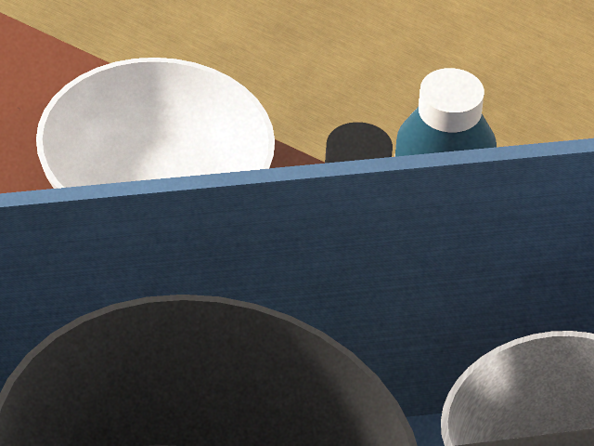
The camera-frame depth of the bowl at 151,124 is 1.75 m.
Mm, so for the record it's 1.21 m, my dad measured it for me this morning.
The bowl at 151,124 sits 1.21 m from the camera.
